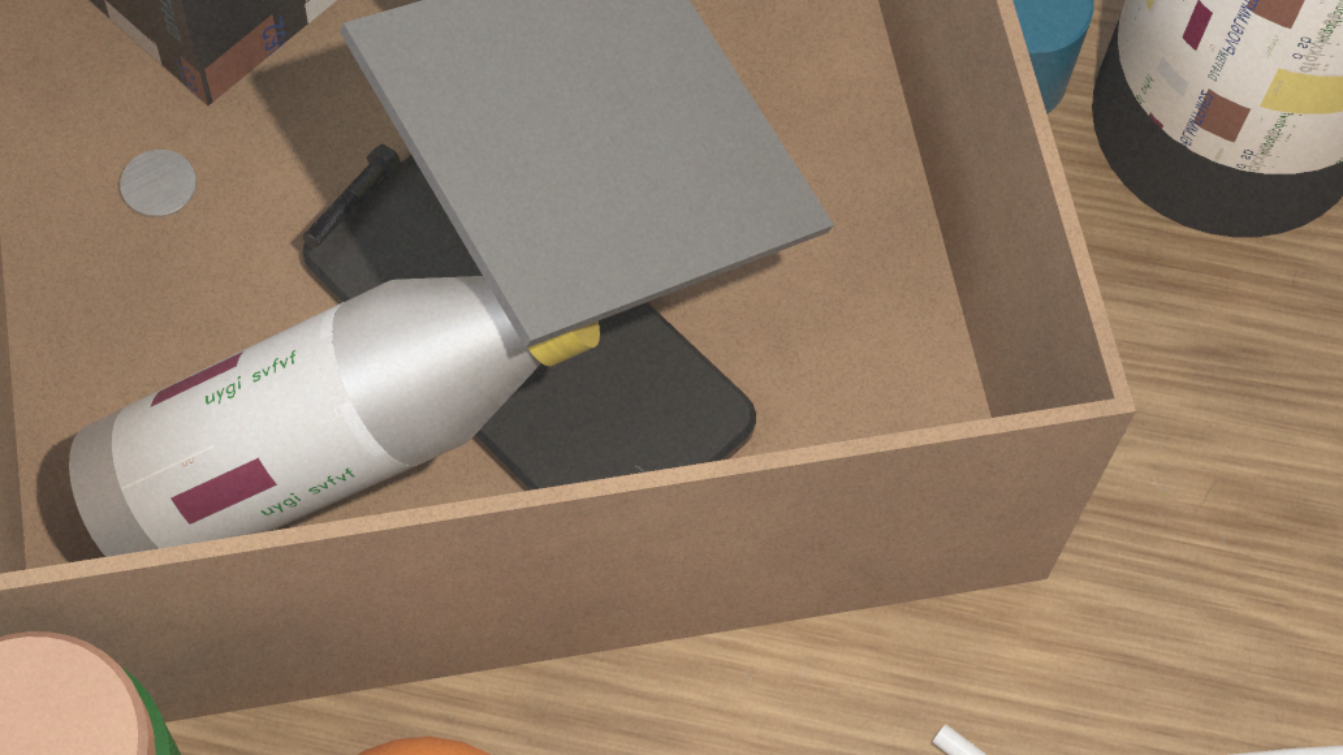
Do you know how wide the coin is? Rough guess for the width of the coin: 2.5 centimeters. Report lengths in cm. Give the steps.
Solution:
Distance ≈ 75.3 cm
Edges: (120, 184), (195, 184)
Apparent size = 195 - 120 = 75 px
Focal length ≈ 2380 px
Actual size = distance * apparent size / focal length = 75.3 * 75 / 2380 = 2.4 cm
